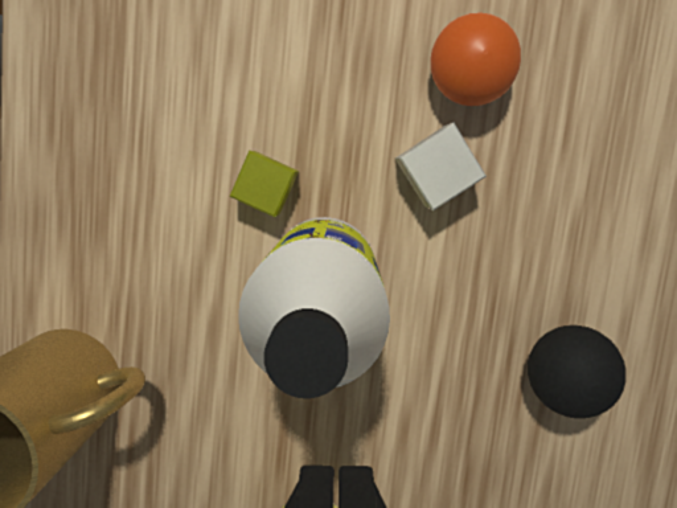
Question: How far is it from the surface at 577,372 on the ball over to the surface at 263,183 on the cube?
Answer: around 0.212 m

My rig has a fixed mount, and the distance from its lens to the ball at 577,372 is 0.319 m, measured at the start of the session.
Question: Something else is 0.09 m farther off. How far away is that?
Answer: 0.409 m

